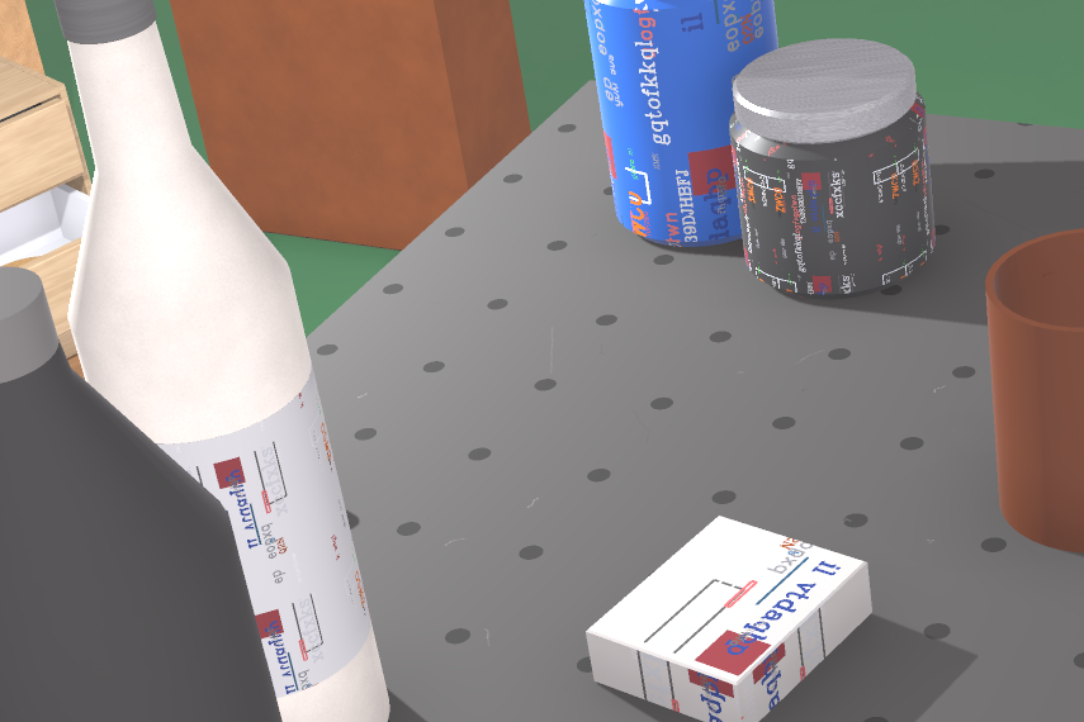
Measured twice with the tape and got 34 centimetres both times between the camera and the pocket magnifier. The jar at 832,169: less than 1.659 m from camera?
Yes
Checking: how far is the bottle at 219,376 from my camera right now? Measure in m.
Roughly 0.865 m
